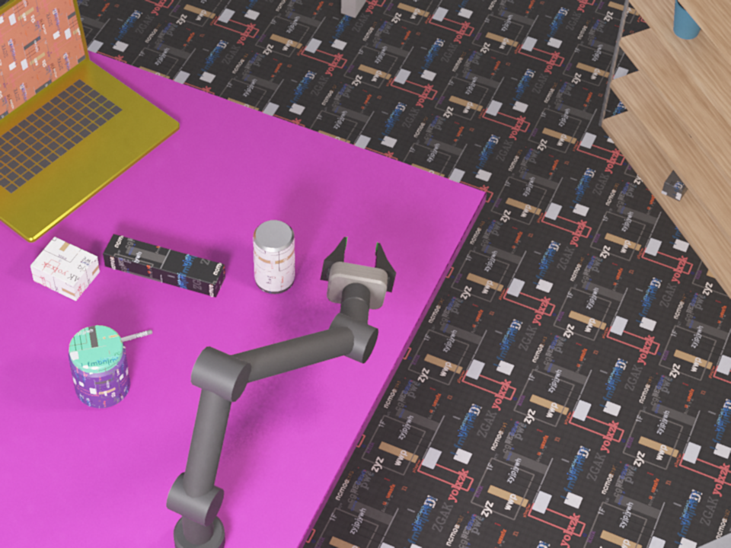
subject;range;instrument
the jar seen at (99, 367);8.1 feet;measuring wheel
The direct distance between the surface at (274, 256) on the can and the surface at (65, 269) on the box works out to 1.1 feet.
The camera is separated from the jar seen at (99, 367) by 8.1 feet.
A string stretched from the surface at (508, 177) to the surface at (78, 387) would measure 4.7 feet.
